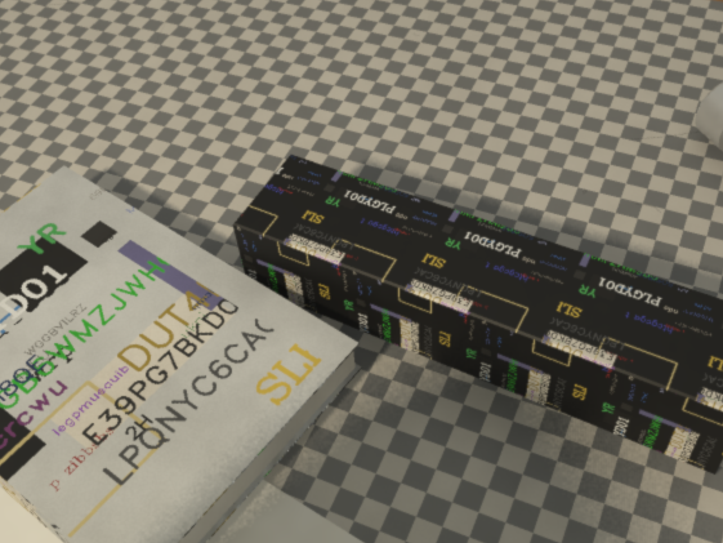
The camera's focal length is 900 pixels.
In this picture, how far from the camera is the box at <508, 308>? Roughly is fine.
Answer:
33 centimetres
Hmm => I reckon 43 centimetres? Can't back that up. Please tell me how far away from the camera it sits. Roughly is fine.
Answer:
33 centimetres
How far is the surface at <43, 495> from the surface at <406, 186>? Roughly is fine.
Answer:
21 centimetres
